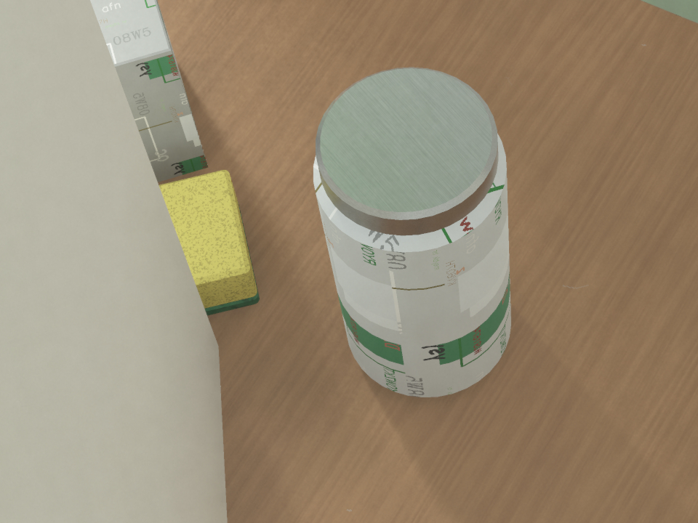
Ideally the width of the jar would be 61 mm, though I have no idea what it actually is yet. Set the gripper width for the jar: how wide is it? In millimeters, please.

70 millimeters.

